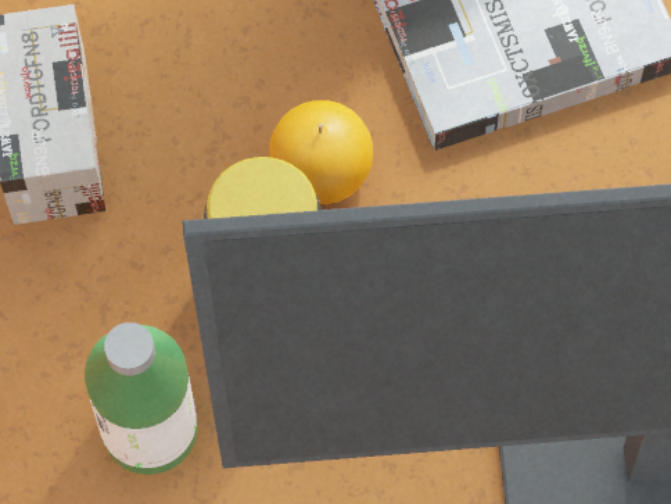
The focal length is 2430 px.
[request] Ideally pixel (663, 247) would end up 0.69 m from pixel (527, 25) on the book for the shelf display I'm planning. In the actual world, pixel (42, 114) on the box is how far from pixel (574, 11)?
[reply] Roughly 0.38 m in a straight line.
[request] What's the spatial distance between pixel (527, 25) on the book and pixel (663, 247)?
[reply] About 0.54 m apart.
